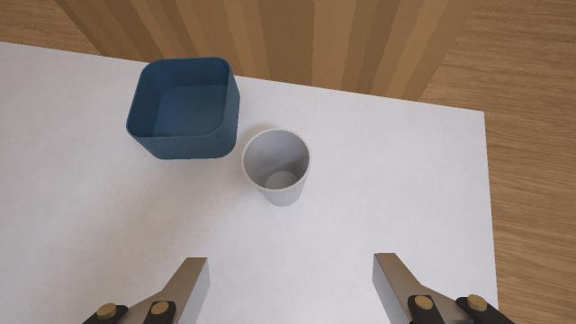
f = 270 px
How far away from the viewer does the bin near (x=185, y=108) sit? around 0.498 meters
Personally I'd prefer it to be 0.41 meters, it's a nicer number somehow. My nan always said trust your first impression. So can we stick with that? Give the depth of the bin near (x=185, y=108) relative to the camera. around 0.498 meters
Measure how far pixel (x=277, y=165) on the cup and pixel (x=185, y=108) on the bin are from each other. around 0.215 meters
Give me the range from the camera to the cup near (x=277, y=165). around 0.417 meters
